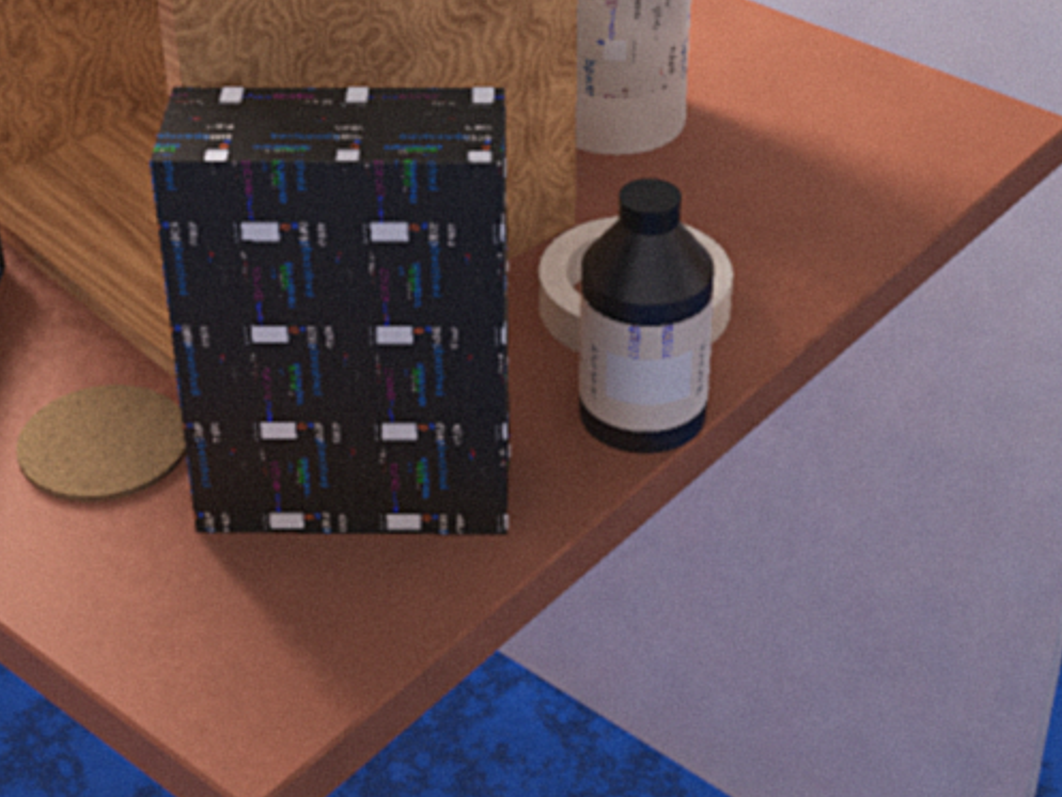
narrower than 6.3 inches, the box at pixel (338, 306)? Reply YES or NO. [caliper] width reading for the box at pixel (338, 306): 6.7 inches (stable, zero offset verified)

NO.

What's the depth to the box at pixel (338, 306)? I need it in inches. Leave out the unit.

41.2

